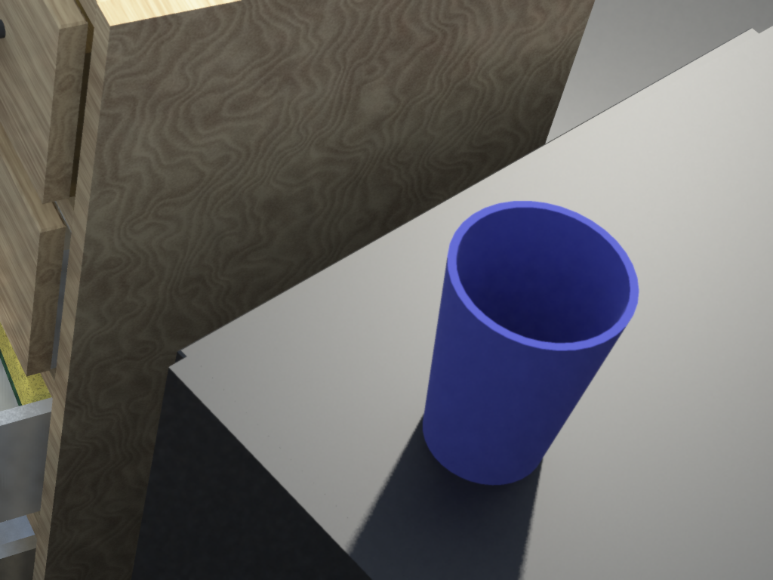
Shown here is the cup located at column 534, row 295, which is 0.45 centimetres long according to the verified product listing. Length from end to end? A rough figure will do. It looks closer to 10 centimetres, so I'd double-check that 0.45 centimetres.
